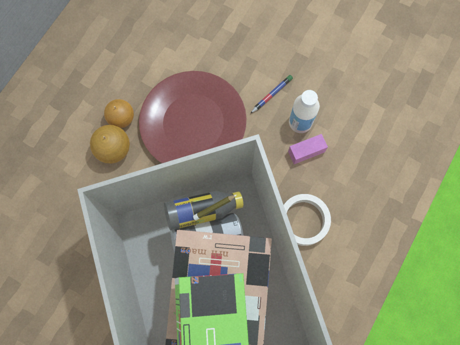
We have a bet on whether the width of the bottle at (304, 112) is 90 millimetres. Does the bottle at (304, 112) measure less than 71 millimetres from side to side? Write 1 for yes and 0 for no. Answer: 1
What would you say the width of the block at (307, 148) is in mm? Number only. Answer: 36
